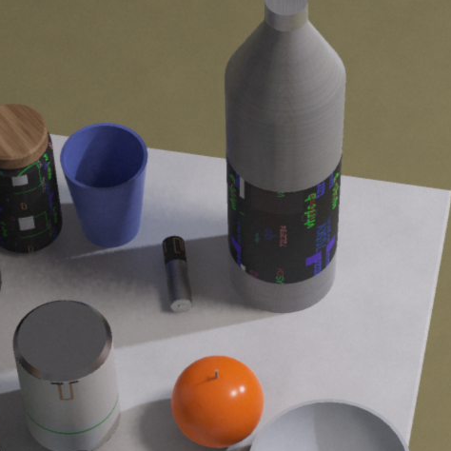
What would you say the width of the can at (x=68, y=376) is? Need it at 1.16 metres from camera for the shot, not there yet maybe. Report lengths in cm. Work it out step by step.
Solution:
Distance ≈ 153.2 cm
Endpoints: (20, 384), (115, 368)
Size in the image = √((115 - 20)² + (384 - 368)²) = 96 px
Focal length ≈ 2050 px
Physical size = distance × size in the image / focal length = 153.2 × 96 / 2050 = 7.2 cm
